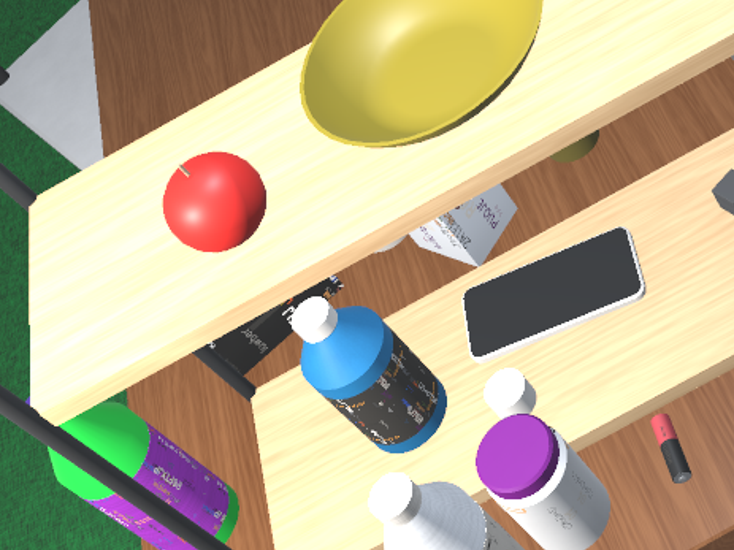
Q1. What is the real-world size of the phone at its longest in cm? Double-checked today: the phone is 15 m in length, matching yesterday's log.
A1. It looks closer to 14.9 cm, so I'd double-check that 15 m.

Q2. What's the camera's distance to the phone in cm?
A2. Approx. 105.7 cm.

